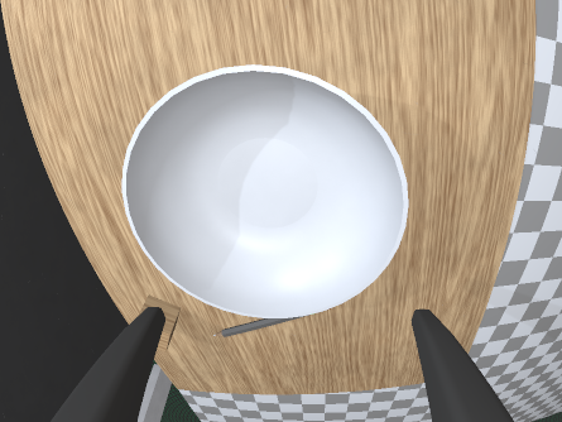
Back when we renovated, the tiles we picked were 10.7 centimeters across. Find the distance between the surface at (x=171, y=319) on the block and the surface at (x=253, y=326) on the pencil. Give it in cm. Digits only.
8
